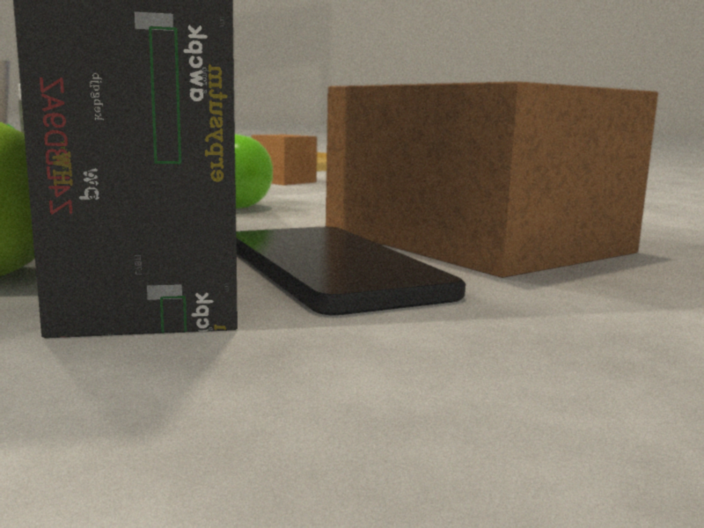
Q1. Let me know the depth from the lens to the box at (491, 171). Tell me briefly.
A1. Estimated at 30.7 cm.

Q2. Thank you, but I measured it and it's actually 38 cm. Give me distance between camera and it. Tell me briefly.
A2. That's 38 cm.

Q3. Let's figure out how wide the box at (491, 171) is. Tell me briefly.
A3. 11 cm

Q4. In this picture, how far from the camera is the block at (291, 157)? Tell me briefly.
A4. The camera is 82.2 cm from the block at (291, 157).

